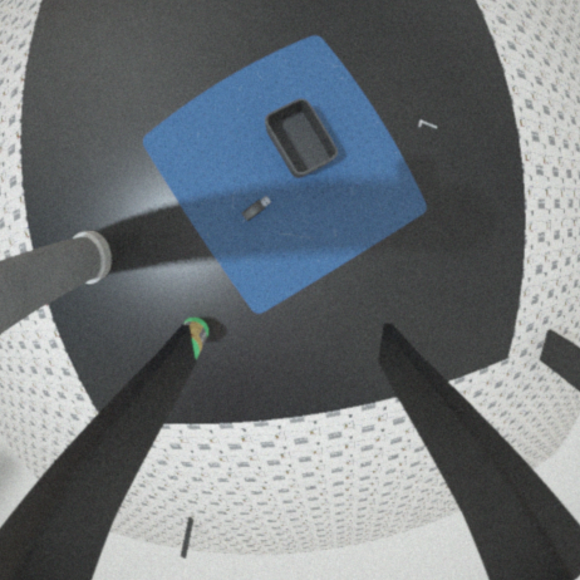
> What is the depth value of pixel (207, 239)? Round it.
The depth is 39 cm.
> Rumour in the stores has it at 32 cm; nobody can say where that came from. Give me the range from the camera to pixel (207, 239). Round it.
Roughly 39 cm from the viewpoint.
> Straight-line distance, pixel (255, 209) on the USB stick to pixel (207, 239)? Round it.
About 9 cm, straight-line.
